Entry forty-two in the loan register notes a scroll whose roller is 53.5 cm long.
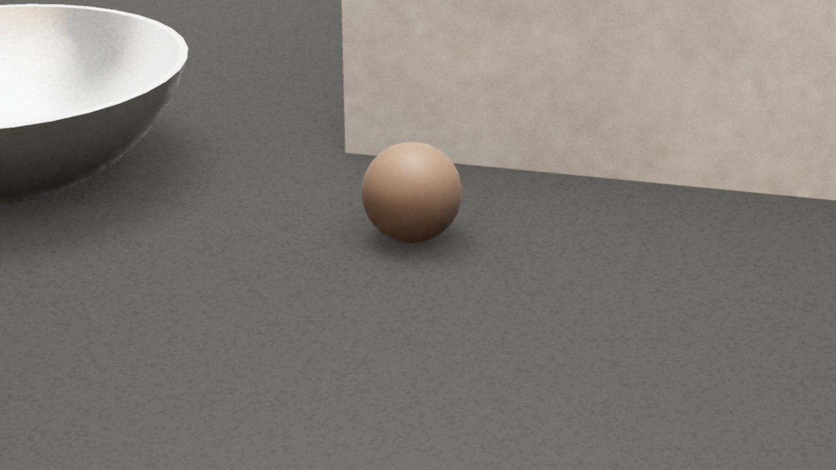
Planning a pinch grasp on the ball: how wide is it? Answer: 3.6 cm
